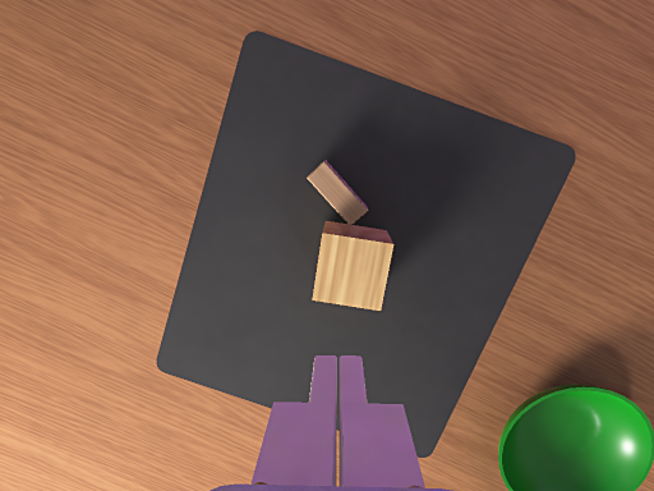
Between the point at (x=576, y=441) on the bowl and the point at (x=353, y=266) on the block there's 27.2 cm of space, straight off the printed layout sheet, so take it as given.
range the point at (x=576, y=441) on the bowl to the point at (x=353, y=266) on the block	27.2 cm
